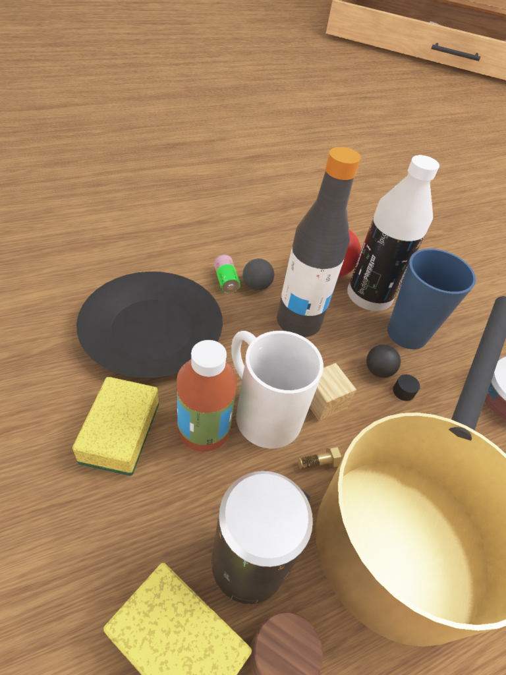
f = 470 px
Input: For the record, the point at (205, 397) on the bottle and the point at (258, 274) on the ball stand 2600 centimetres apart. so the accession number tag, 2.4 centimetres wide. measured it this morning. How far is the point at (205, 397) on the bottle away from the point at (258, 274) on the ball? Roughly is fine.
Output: I think there's been a mix-up: it looks like 25 centimetres, not 2600 centimetres.
